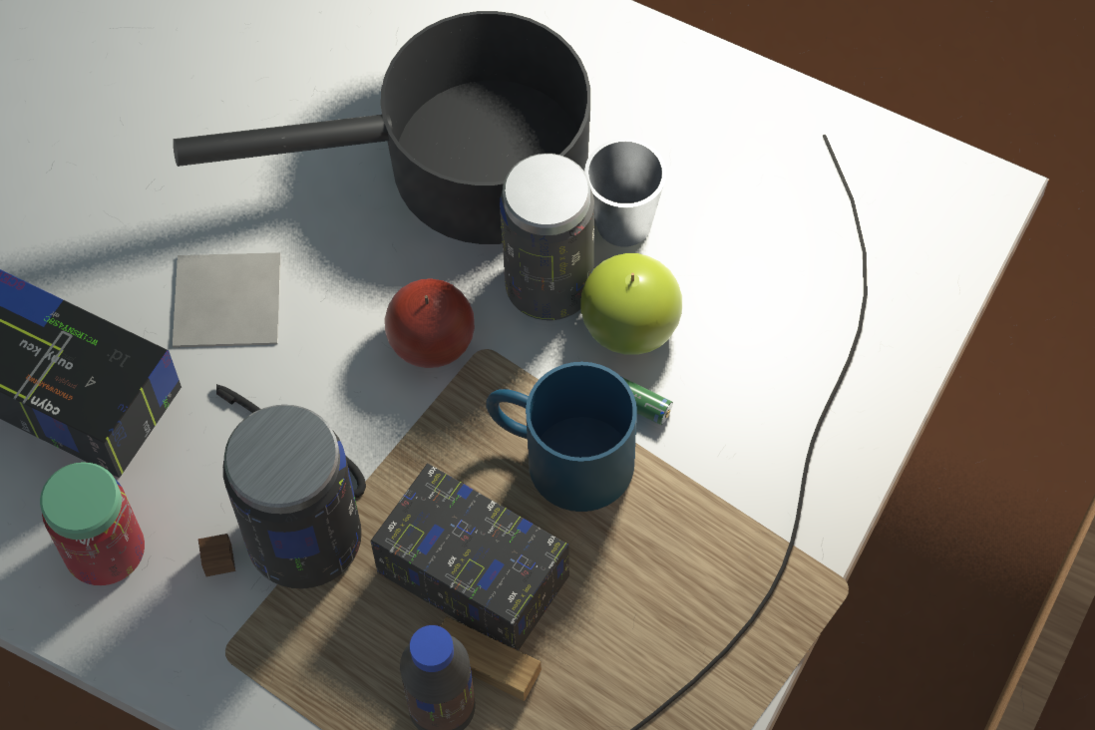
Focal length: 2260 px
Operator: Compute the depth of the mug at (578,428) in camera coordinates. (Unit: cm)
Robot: 179 centimetres, roughly.
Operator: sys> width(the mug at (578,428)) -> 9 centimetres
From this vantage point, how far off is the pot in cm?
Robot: 184 centimetres.
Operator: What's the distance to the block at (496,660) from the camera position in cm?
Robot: The depth is 161 centimetres.
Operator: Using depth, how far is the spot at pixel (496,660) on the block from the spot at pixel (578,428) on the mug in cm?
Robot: Straight line: 20 centimetres.
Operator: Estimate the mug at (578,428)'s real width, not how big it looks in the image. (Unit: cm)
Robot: From what you told me, 9 centimetres.
